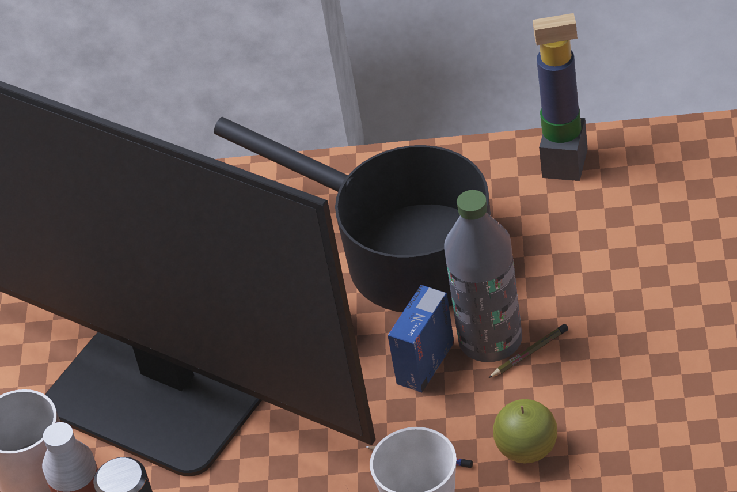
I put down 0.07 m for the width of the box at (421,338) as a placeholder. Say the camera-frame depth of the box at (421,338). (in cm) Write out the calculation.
True size ≈ 10.3 cm
Opposite edges: (395, 378), (447, 297)
Size in pixels = √((447 − 395)² + (378 − 297)²) = 96 px
Focal length ≈ 2380 px
Distance = focal length × true size / size in pixels = 2380 × 10.3 / 96 = 255.4 cm
